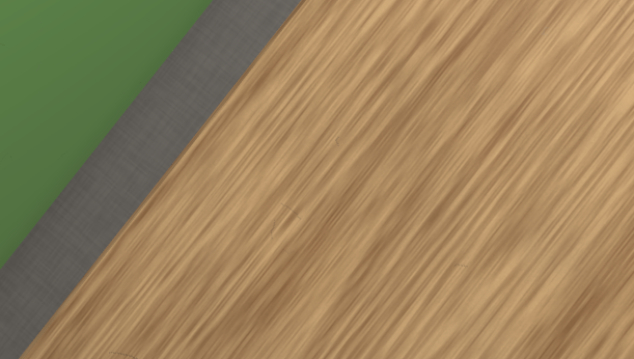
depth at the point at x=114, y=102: 100 cm
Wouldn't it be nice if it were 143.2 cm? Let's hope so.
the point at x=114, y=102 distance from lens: 100 cm
